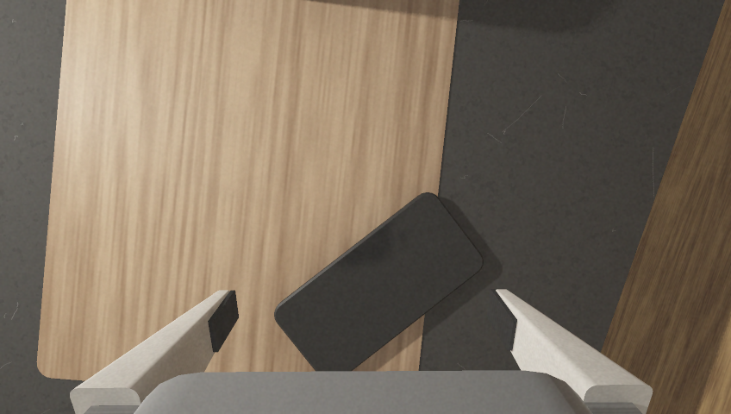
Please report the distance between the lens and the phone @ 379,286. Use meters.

Approx. 0.236 metres.

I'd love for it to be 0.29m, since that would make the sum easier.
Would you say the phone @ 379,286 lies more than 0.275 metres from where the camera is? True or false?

False.

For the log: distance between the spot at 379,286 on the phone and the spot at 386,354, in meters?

Approx. 0.056 metres.

